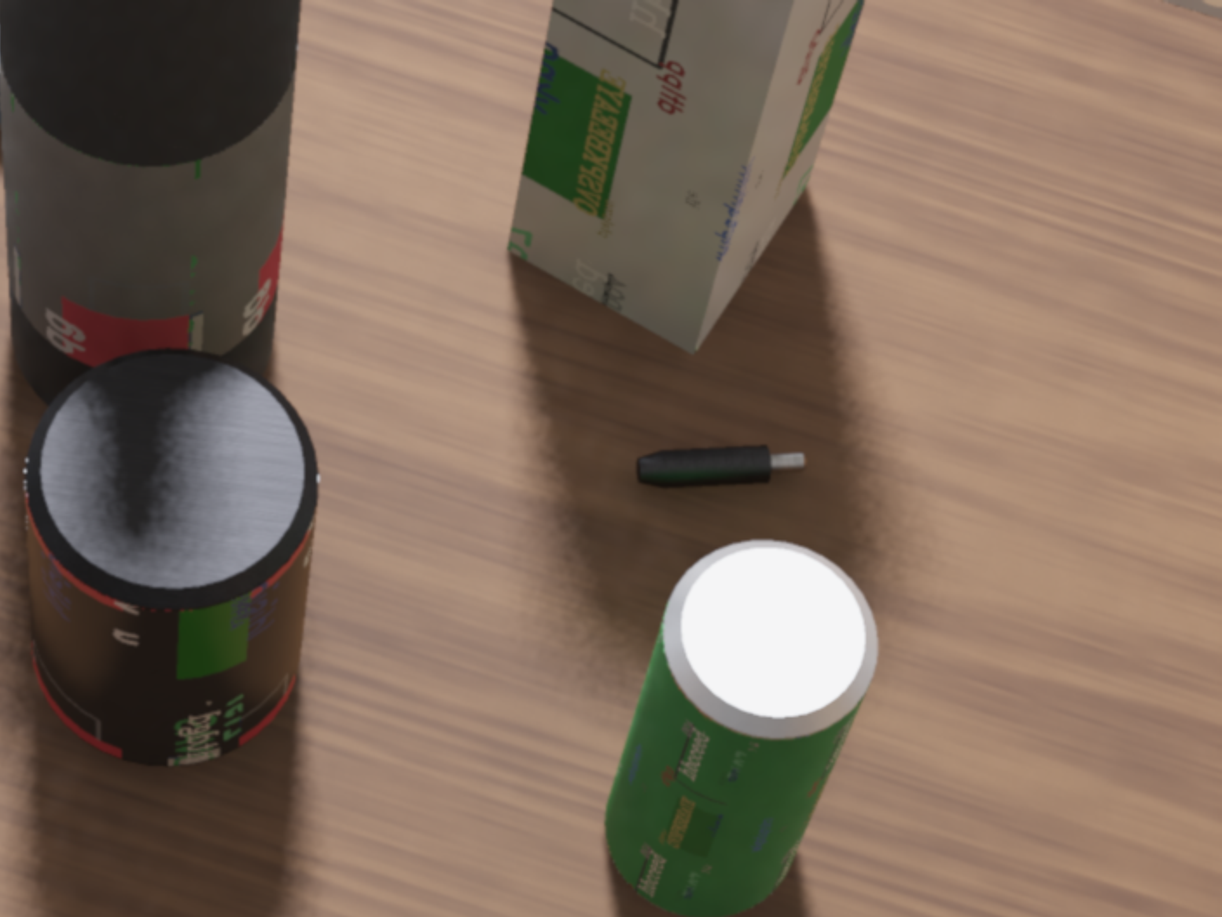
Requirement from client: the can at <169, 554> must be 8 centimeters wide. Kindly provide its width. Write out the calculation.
Depth ≈ 98.9 cm
Edge pixels: (28, 556), (311, 556)
Size in pixels = 311 - 28 = 283 px
Focal length ≈ 3890 px
Actual size = depth · size in pixels / focal length = 98.9 · 283 / 3890 = 7.2 cm
